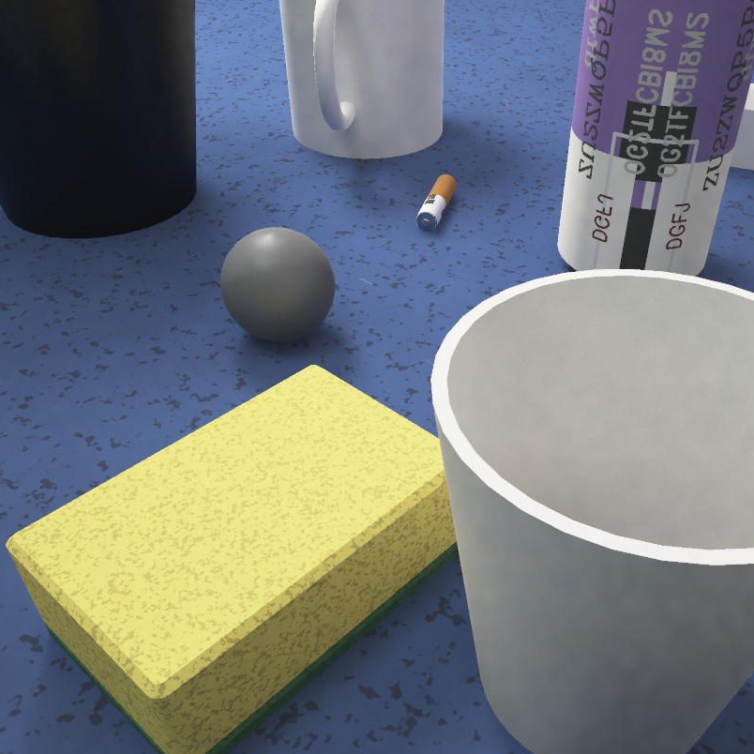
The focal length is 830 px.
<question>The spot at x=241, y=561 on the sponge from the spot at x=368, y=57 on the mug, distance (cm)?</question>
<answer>32.3 centimeters</answer>
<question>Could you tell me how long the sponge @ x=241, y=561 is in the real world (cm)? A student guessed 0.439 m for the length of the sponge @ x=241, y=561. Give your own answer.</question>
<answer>10.2 centimeters</answer>
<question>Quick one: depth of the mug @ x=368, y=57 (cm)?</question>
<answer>42.5 centimeters</answer>
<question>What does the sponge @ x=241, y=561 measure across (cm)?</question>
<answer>7.1 centimeters</answer>
